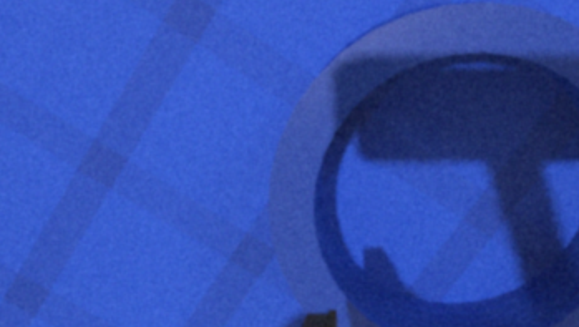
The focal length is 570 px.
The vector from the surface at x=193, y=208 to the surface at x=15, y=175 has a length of 5 centimetres.
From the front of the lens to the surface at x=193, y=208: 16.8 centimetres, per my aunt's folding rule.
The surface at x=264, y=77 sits 15.4 centimetres from the camera.
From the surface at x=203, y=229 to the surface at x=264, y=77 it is 4.8 centimetres.
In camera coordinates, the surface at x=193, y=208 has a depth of 16.8 centimetres.
